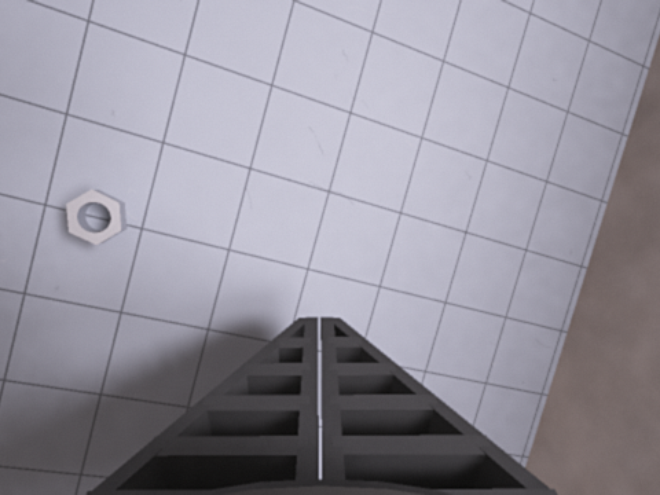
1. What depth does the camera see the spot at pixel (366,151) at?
13 centimeters
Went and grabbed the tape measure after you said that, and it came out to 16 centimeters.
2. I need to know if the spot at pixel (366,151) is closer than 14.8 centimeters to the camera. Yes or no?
no
